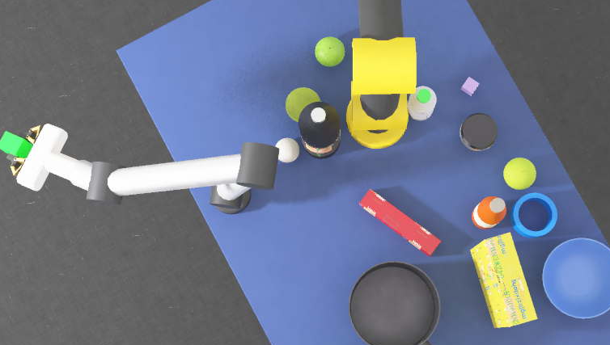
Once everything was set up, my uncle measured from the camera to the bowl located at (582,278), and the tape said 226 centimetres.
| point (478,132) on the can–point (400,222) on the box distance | 23 centimetres |
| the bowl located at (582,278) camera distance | 226 centimetres |
